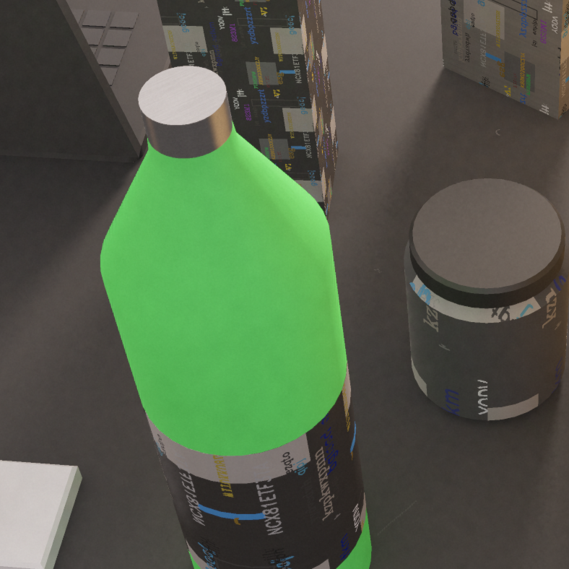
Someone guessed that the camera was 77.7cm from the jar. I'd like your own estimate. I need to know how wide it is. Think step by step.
Depth ~ 74.9 cm
Edge pixels: (406, 299), (568, 299)
Span in pixels = 568 - 406 = 162 px
Focal length ~ 1480 px
True span = depth * span in pixels / focal length = 74.9 * 162 / 1480 = 8.2 cm
